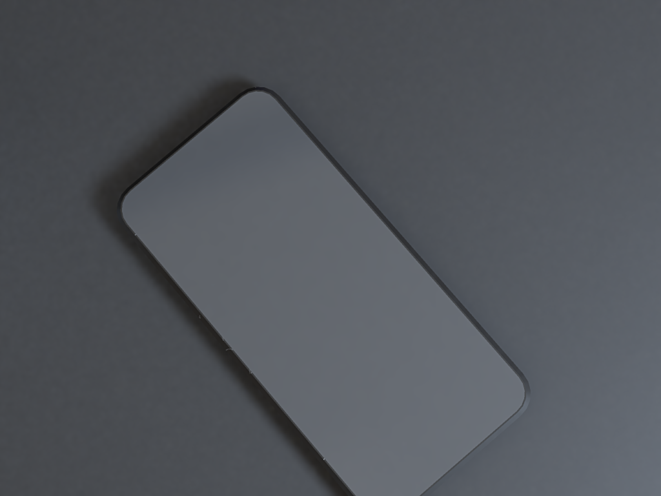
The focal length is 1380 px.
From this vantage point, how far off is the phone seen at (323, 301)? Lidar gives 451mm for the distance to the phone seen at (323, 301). 451mm
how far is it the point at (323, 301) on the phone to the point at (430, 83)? 83mm
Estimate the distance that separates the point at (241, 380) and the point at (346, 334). 39mm
